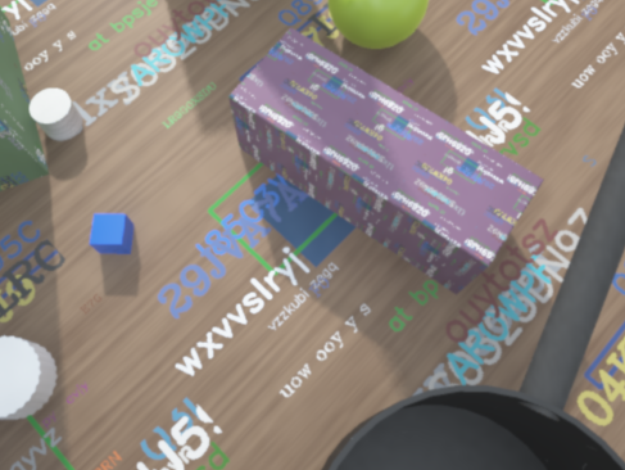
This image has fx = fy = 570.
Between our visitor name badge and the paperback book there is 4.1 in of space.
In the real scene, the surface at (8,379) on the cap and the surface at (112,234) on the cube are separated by 4.3 in, point to point.
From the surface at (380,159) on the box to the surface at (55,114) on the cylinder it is 9.5 in.
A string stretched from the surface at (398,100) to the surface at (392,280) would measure 4.9 in.
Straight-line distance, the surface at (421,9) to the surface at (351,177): 6.4 in.
